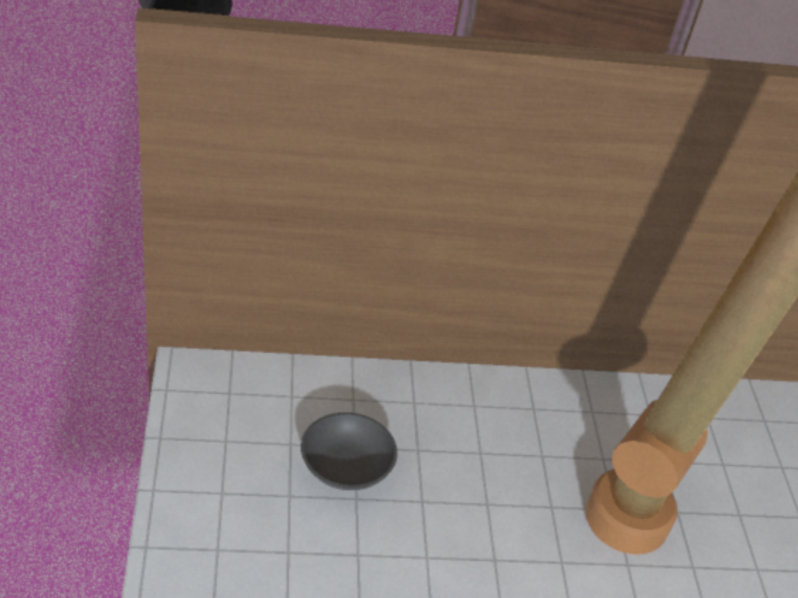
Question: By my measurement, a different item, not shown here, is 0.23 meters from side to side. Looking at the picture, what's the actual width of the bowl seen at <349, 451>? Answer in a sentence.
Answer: Measured across, the bowl seen at <349, 451> comes to 0.09 meters.

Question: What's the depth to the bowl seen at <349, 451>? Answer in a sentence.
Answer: The distance between the lens and the bowl seen at <349, 451> is 1.03 meters.

